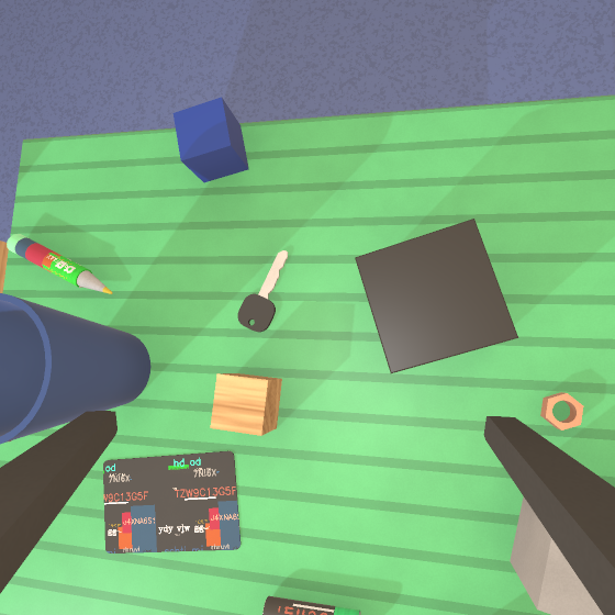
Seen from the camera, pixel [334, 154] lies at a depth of 0.27 m.
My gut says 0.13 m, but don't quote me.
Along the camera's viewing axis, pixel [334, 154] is 0.27 m out.
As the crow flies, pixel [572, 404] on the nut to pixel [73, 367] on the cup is 0.239 m.
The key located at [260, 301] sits 0.264 m from the camera.
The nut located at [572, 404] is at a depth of 0.218 m.
